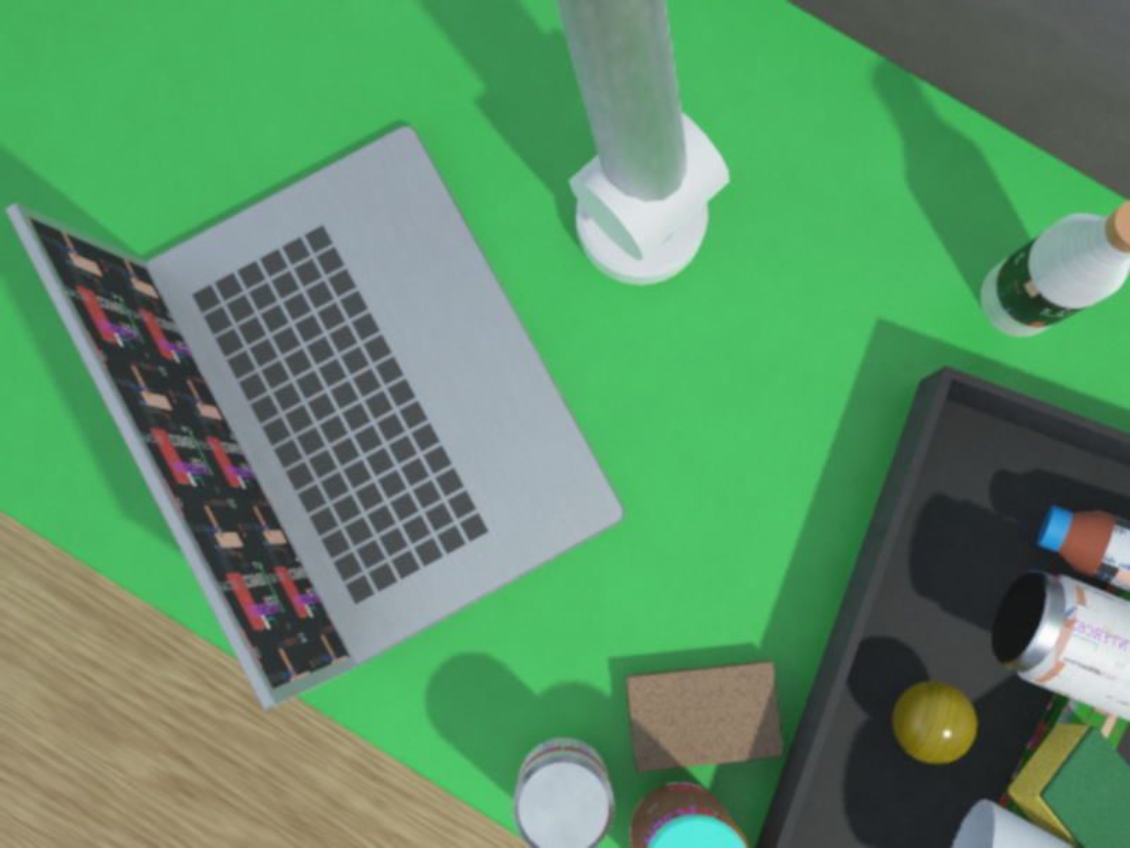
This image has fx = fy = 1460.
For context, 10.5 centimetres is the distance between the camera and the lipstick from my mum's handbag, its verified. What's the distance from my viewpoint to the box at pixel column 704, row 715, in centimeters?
Approximately 104.7 centimetres.
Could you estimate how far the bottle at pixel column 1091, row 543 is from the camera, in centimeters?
Approximately 101.2 centimetres.
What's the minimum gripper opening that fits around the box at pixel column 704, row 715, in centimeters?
Approximately 6.9 centimetres.
